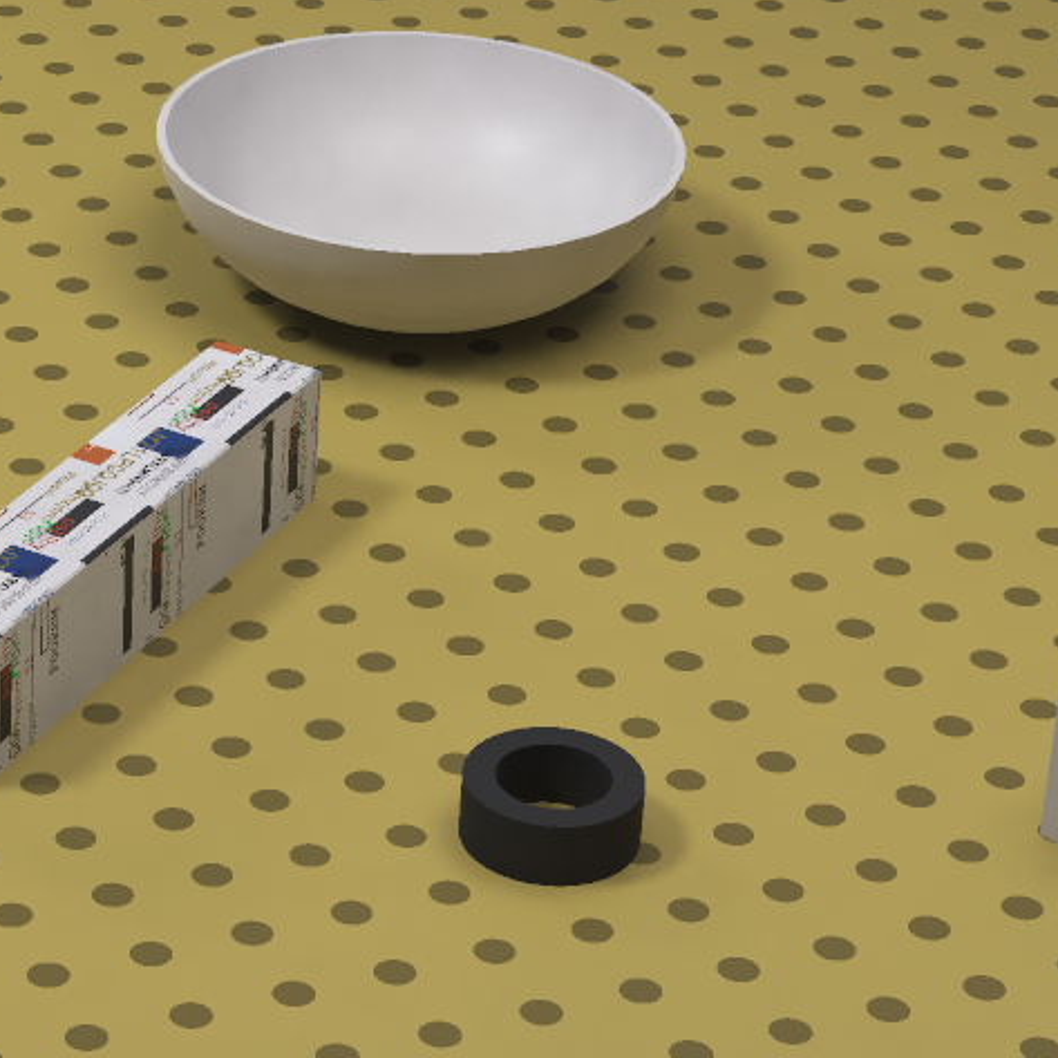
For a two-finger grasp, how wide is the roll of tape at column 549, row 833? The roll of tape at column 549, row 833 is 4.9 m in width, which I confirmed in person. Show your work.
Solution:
4.9 m can't be right, so I'll go by the picture.
Distance from the camera ≈ 118.4 cm
Endpoints: (462, 800), (643, 813)
Span in the image = √((643 - 462)² + (813 - 800)²) = 181 px
Focal length ≈ 4400 px
Real span = distance from the camera × span in the image / focal length = 118.4 × 181 / 4400 = 4.9 cm
